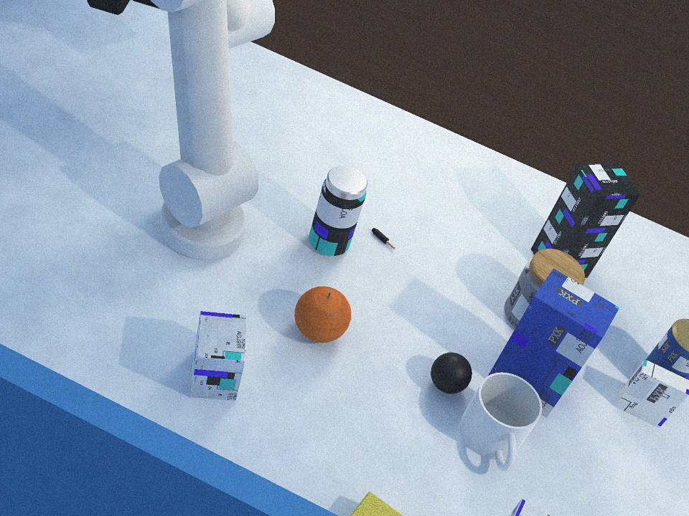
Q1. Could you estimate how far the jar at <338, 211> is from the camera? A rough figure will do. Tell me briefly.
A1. 1.26m or so.

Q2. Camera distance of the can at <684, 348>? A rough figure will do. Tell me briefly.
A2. Close to 1.19m.

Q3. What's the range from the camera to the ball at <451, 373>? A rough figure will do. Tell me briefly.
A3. Estimated at 1.16m.

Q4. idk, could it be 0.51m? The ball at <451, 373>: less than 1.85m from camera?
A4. Yes.

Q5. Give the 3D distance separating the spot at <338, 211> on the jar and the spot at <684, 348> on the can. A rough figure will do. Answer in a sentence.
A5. That's roughly 0.52m.

